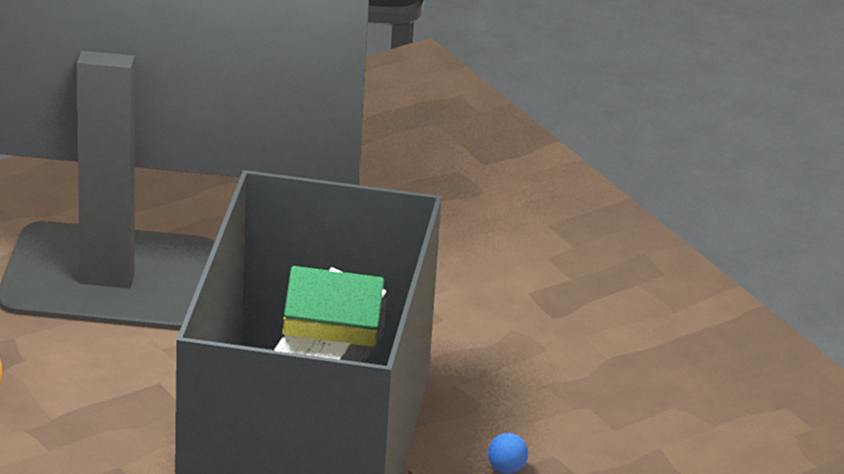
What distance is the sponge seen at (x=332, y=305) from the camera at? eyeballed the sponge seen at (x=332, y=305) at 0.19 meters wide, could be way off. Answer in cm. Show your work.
Real span ≈ 8.9 cm
Opposite edges: (287, 300), (379, 312)
Apparent span = √((379 − 287)² + (312 − 300)²) = 93 px
Focal length ≈ 3090 px
Depth = focal length × real span / apparent span = 3090 × 8.9 / 93 = 295.7 cm
